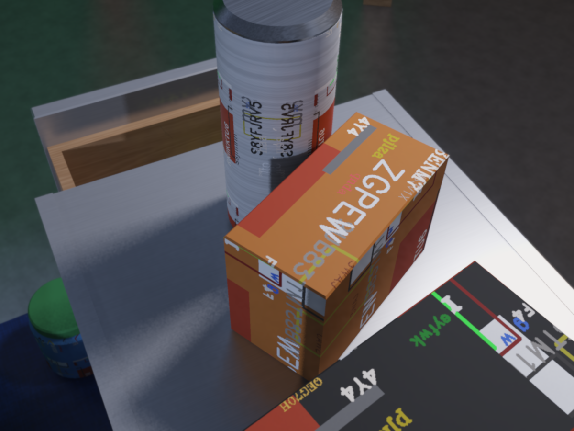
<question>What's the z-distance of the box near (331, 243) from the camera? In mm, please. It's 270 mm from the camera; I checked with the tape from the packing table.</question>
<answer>270 mm</answer>
